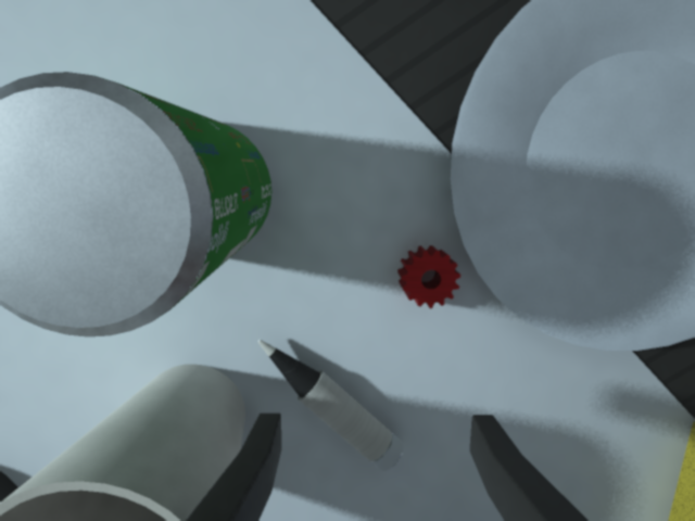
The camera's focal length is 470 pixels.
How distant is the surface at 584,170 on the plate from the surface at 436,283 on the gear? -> About 9.2 cm.
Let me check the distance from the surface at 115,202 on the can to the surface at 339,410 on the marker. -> About 16.3 cm.
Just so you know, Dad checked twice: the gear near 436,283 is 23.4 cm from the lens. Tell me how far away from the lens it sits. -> 23.4 cm.
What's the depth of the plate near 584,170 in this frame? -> About 23.1 cm.
